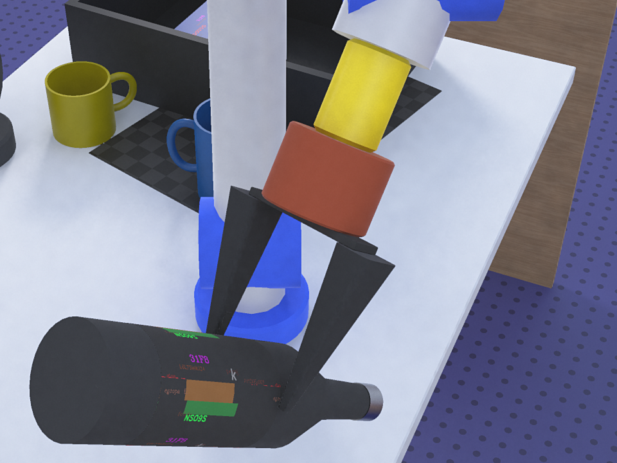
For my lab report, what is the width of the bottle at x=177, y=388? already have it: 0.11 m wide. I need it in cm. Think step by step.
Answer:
Physical span: about 11.0 cm, as given
No estimate is needed, so the answer is 11.0 cm.
